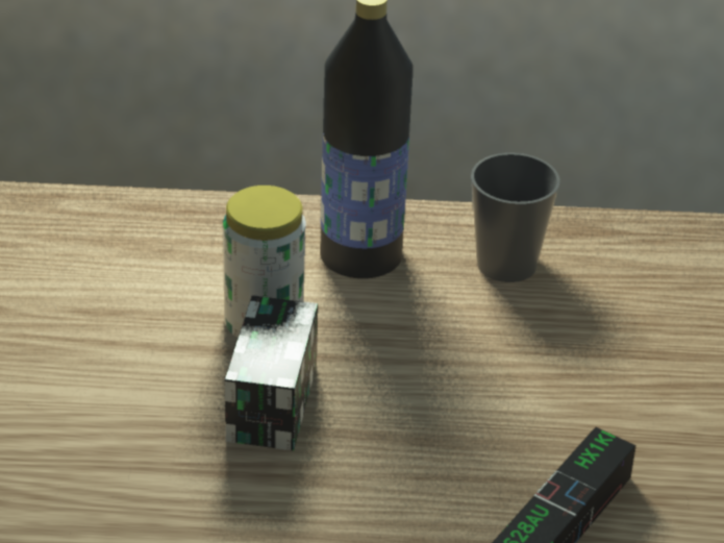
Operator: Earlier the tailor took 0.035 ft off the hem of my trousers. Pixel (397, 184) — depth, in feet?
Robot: 6 ft
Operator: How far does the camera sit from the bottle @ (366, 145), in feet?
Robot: 6 ft
